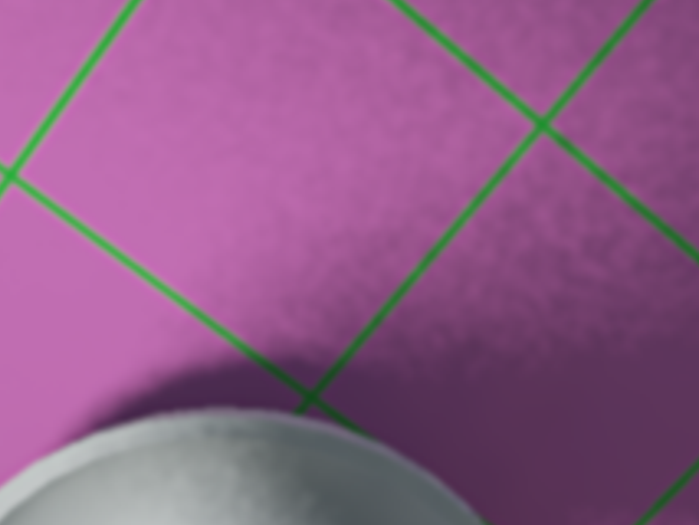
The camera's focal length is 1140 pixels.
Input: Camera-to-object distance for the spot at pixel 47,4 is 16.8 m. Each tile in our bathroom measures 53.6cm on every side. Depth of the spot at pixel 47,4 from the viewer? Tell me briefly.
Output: About 16.8cm, going by the photo. Is 16.8 m a typo?
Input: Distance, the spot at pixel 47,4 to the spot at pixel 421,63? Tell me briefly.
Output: It comes to 5.3cm.
